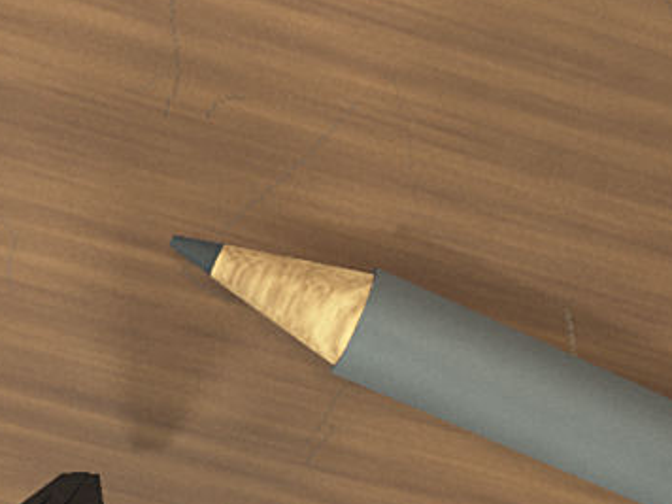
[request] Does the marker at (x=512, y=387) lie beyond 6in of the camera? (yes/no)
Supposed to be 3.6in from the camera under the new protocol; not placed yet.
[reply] No.
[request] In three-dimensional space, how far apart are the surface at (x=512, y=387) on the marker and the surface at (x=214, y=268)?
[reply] Approximately 1.9in.
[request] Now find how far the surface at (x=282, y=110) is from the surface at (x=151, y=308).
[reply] Approximately 1.5in.
